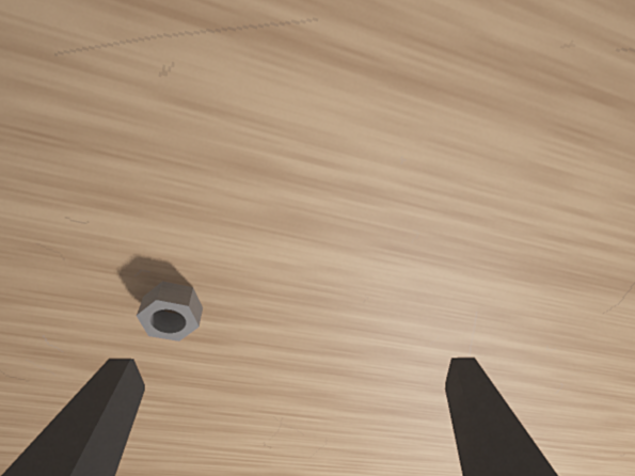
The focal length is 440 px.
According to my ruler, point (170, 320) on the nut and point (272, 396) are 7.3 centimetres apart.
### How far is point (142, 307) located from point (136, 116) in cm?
7.4

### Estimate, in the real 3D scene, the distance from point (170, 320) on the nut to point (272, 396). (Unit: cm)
7.3

